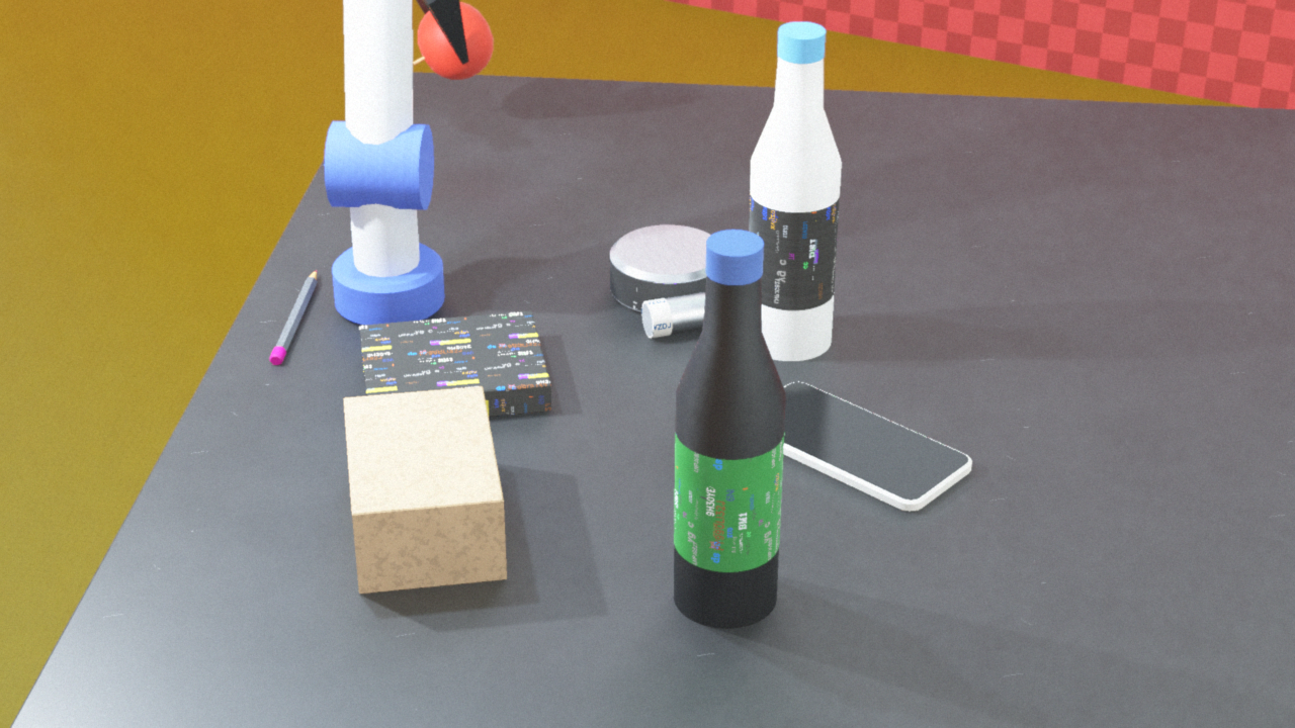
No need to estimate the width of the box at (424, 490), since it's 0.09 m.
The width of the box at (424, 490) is 0.09 m.
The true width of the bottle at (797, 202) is 0.06 m.
